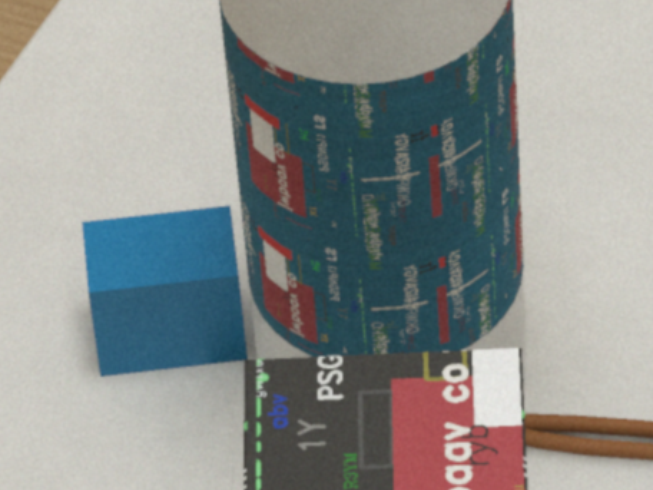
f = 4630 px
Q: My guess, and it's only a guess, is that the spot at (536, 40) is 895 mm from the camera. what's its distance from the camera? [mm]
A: 1395 mm.
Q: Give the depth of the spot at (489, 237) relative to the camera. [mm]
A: 1237 mm.
